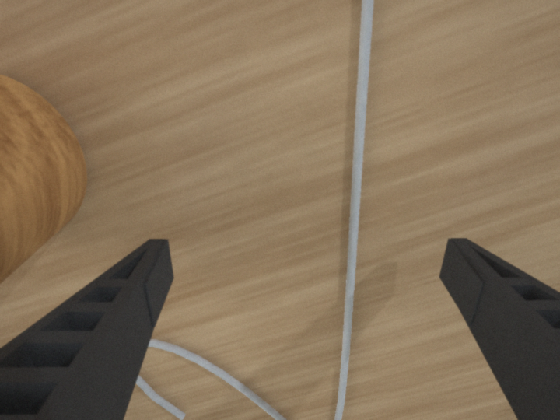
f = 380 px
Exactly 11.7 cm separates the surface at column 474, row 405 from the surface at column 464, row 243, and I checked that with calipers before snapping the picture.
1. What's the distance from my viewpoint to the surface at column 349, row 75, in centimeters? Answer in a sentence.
The camera is 13 cm from the surface at column 349, row 75.
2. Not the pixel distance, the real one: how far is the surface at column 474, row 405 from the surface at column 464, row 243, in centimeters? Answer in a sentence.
The stated value is 11.7 cm.
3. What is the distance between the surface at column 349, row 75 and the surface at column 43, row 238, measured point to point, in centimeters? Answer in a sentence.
I get 11.5 cm.
